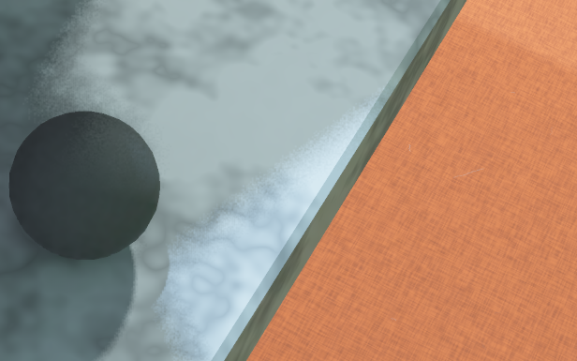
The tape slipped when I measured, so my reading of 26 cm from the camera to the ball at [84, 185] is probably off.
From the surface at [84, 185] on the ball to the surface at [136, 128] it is 5 cm.
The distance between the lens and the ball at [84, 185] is 23.8 cm.
